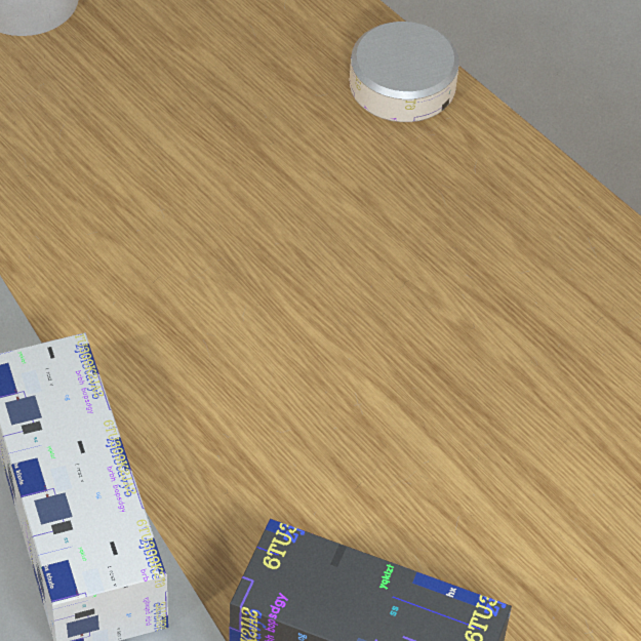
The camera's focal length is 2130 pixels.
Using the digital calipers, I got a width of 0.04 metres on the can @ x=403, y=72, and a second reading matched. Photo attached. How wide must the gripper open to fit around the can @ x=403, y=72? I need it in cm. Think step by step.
Real size = 4.0 cm (as stated)
Answer: 4.0 cm
